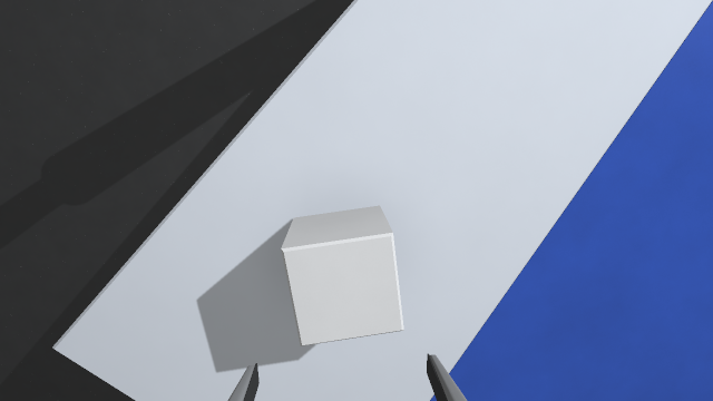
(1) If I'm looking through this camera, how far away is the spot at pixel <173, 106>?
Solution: 100.5 centimeters
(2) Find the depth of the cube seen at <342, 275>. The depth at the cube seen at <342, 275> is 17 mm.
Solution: It looks closer to 16.9 centimeters, so I'd double-check that 17 mm.
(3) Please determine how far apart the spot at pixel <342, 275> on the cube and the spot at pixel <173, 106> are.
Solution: 103.8 centimeters
